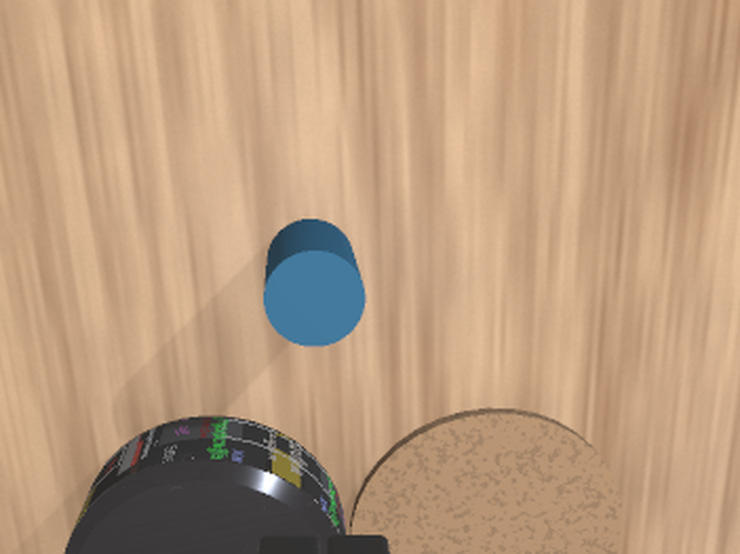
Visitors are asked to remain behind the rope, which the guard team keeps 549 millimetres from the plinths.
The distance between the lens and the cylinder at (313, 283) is 199 millimetres.
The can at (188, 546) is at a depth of 219 millimetres.
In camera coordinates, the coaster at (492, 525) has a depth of 263 millimetres.
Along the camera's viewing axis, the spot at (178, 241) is 229 millimetres out.
